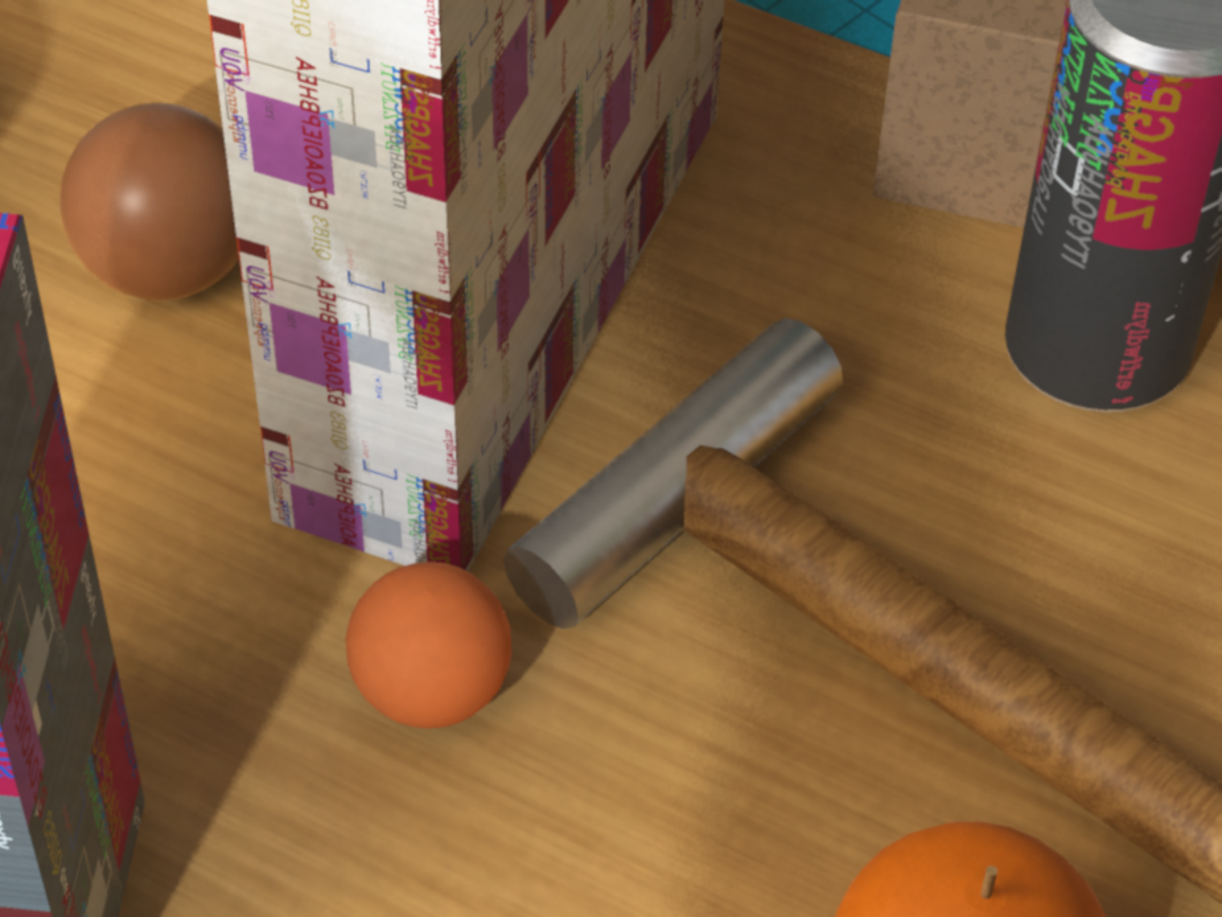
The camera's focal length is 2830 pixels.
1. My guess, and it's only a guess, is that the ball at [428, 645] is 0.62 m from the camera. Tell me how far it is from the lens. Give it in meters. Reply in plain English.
The camera sees the ball at [428, 645] at a depth of 0.708 m.
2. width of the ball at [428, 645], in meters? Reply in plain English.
Edge to edge, the ball at [428, 645] spans 0.042 m.
